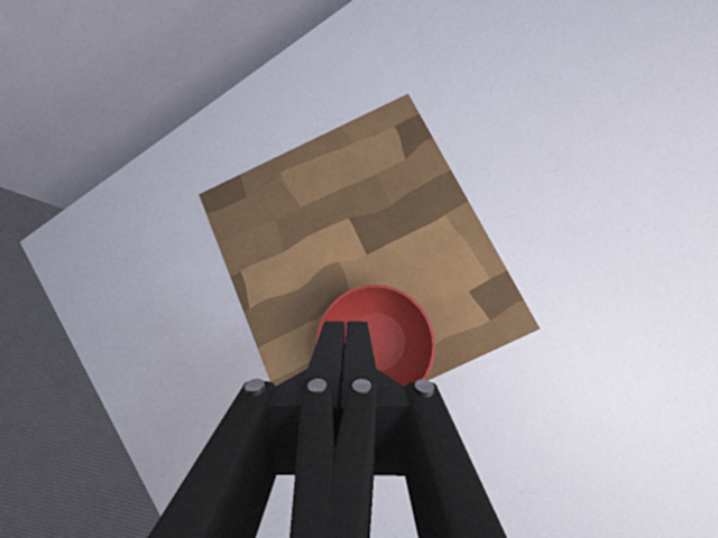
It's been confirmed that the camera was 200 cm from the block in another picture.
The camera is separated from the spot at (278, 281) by 39.5 cm.
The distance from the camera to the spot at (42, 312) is 143.3 cm.
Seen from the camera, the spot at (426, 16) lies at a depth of 43.5 cm.
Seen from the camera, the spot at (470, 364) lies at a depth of 36 cm.
